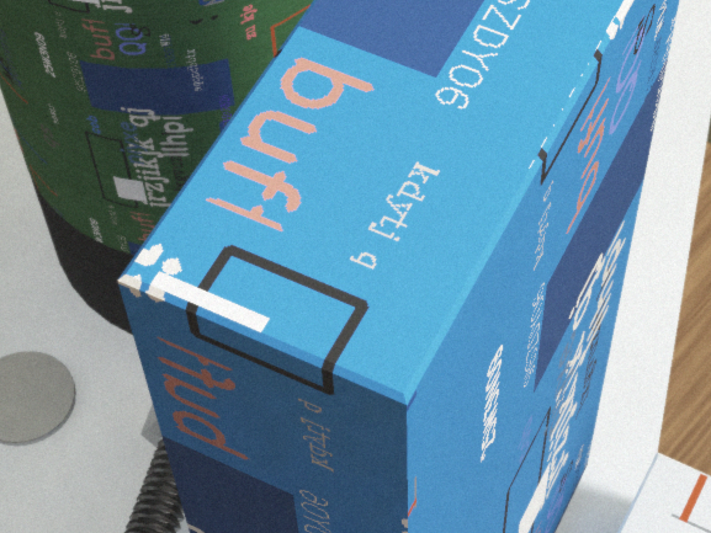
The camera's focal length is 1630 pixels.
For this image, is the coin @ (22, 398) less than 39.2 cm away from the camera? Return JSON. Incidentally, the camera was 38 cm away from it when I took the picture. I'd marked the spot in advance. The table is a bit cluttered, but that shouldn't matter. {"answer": true}
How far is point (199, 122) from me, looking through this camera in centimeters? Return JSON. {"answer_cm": 31.6}
